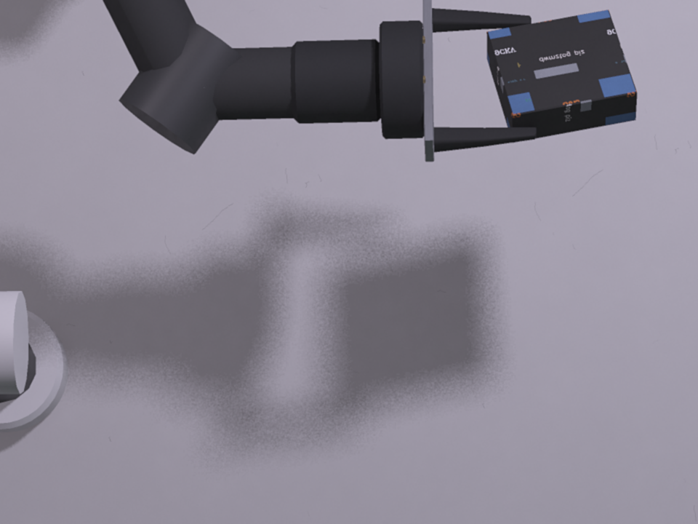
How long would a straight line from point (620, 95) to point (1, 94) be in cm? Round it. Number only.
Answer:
54
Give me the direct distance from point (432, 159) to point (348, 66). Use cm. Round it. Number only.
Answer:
8
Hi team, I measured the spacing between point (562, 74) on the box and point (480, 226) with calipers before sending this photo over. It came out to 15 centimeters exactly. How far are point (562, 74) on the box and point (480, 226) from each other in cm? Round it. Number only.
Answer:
15
